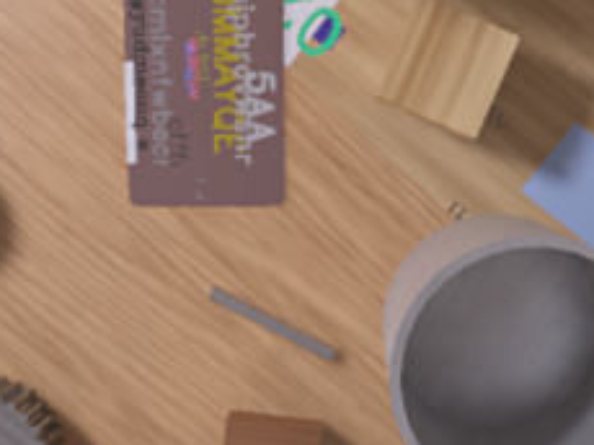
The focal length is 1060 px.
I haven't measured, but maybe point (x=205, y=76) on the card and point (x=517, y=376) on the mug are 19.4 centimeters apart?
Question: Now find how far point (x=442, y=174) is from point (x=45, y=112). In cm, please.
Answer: Around 13.8 centimeters.

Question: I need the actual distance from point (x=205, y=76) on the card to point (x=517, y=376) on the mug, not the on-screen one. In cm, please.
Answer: Estimated: 14.8 centimeters.

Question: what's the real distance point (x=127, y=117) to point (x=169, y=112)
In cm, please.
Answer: That's roughly 1.4 centimeters.

